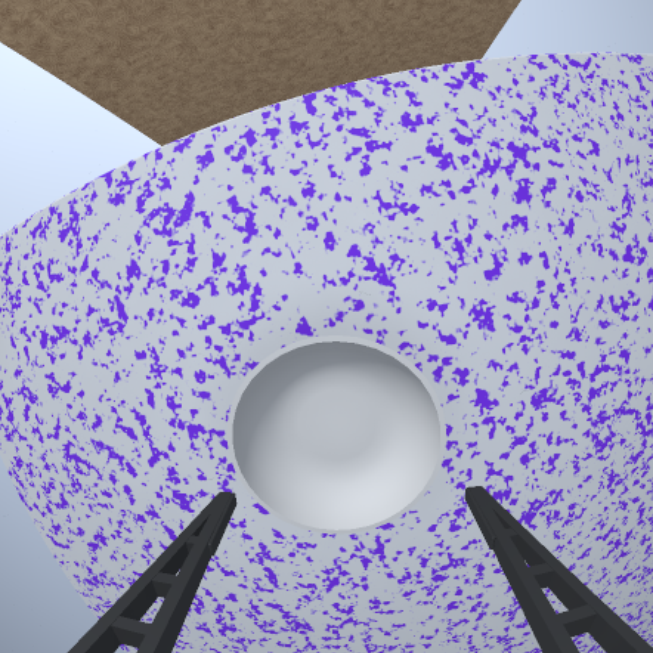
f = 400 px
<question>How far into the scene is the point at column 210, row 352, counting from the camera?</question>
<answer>9 inches</answer>
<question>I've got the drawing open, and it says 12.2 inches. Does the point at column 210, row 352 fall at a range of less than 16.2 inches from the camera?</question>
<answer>Yes</answer>
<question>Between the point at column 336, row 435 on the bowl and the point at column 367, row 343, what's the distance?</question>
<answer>3.6 inches</answer>
